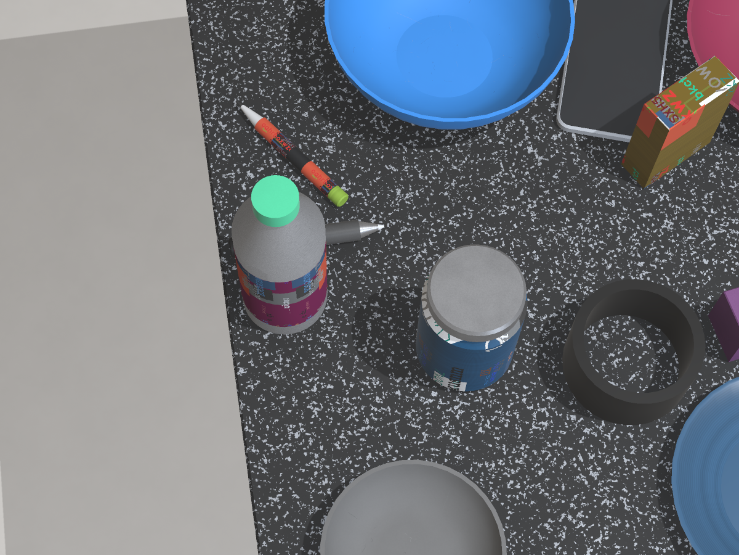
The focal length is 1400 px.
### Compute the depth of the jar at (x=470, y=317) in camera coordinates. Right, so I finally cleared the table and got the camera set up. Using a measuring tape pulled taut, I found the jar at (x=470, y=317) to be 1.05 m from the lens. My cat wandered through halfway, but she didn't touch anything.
1.05 m

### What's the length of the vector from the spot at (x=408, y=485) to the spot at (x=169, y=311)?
0.914 m

